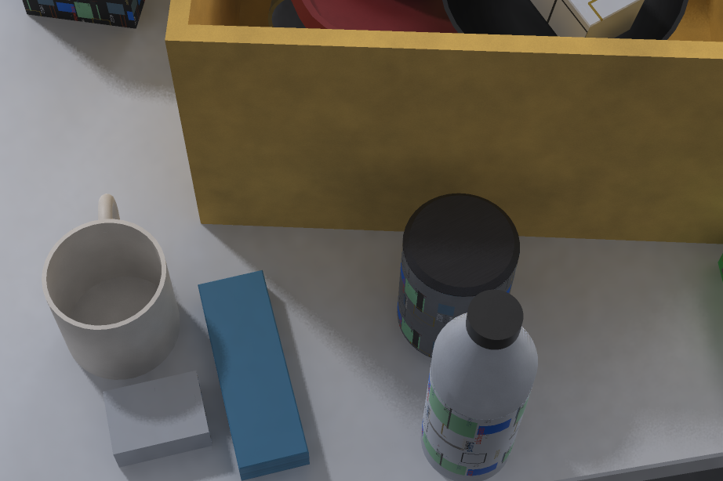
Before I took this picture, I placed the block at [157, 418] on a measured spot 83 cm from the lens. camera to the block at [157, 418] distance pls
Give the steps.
Depth = 83.0 cm (from the question)
No estimate is needed, so the answer is 83.0 cm.
